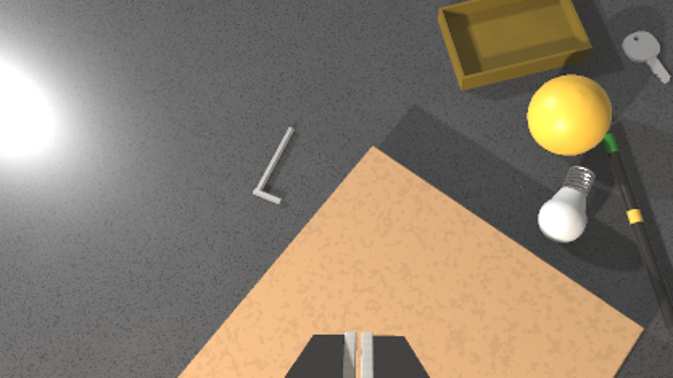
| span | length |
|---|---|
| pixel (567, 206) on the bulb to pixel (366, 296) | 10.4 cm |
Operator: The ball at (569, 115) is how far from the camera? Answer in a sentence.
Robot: The depth of the ball at (569, 115) is 26.7 cm.
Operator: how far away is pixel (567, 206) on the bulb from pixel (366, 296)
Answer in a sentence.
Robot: Pixel (567, 206) on the bulb and pixel (366, 296) are 10.4 cm apart.
